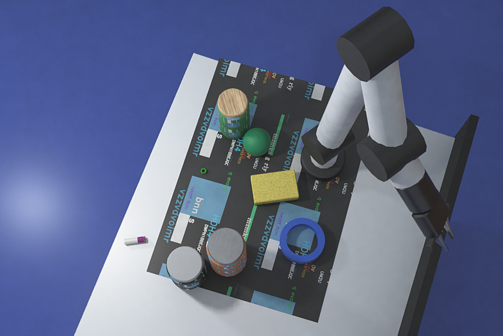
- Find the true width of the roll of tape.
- Approximately 0.3ft.
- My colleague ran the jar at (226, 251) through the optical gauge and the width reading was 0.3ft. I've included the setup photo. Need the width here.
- 0.3ft.
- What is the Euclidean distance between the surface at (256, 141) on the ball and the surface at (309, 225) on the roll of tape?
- Approximately 0.8ft.
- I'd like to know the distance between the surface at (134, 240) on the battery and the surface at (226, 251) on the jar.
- Approximately 1ft.
